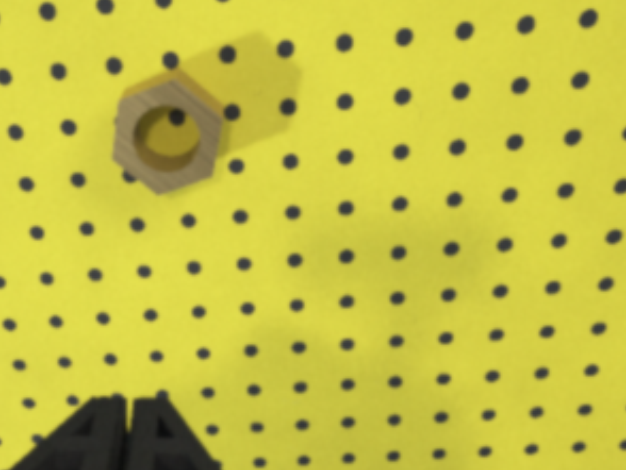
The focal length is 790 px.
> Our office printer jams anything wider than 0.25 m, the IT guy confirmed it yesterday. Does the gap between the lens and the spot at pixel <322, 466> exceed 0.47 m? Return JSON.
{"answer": false}
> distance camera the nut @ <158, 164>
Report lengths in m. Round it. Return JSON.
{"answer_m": 0.3}
